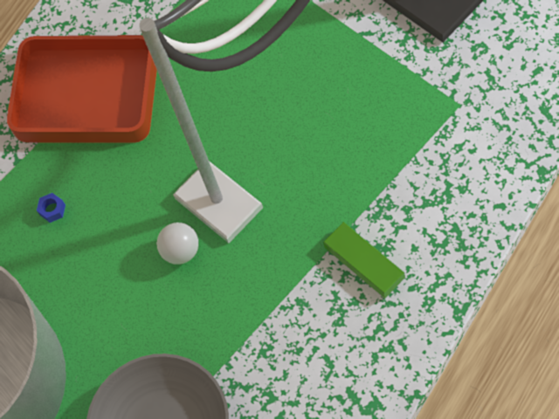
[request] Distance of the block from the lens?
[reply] 1.42 m
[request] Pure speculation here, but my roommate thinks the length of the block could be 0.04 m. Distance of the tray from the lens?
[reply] 1.56 m
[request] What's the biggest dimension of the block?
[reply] 0.09 m
